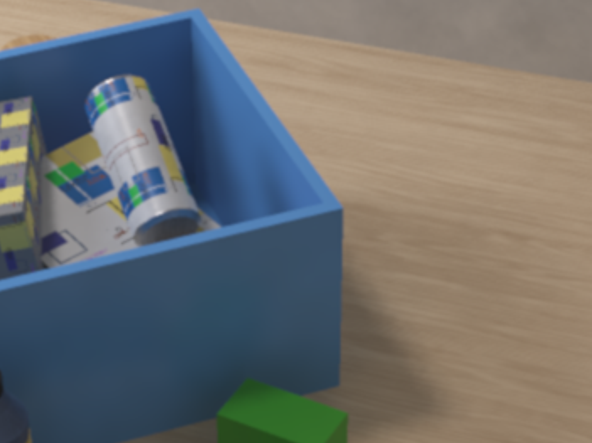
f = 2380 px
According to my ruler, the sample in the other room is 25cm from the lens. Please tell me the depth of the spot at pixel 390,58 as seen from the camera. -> 221cm
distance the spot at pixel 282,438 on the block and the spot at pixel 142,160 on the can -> 24cm
